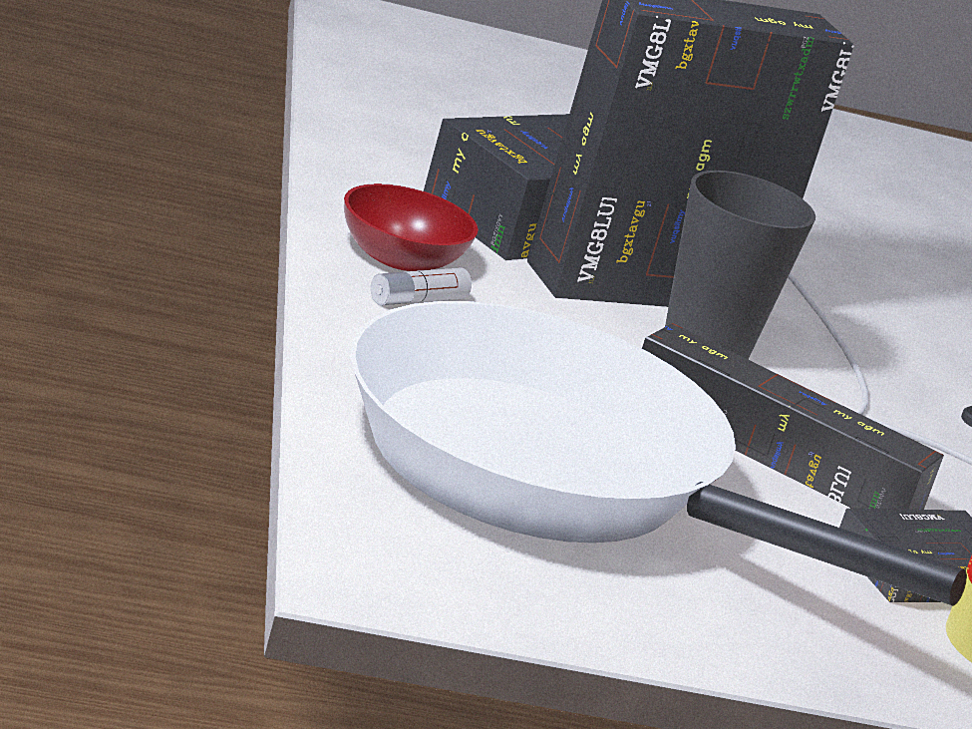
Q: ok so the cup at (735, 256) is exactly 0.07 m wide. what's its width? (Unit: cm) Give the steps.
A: Physical size ≈ 7.0 cm (given)
So the width is 7.0 cm.
